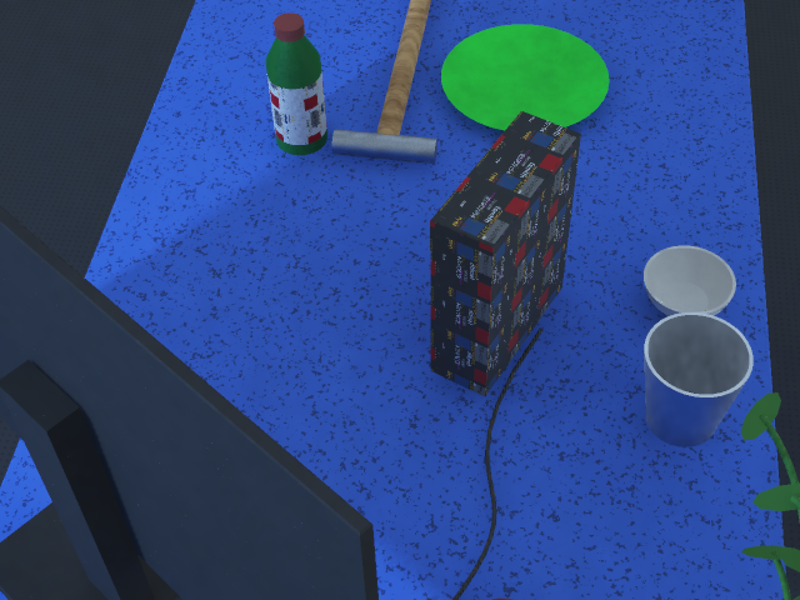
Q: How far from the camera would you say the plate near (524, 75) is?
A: About 1377 millimeters.
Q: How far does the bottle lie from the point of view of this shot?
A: 1235 millimeters, roughly.
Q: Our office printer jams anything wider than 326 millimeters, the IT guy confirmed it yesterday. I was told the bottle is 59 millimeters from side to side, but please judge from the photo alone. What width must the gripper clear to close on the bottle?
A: Looks like 55 millimeters.
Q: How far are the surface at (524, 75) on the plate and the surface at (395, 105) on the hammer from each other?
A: My estimate is 164 millimeters.
